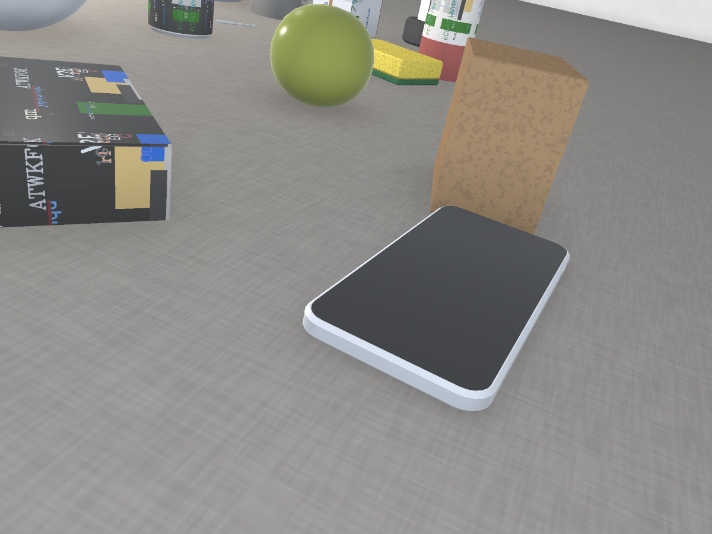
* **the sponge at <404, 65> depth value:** 23.6 inches
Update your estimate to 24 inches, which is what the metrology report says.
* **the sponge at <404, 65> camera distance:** 24 inches
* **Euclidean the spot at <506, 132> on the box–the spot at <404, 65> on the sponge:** 13.3 inches
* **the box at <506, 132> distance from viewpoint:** 11.9 inches
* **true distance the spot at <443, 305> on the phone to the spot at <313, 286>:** 2 inches
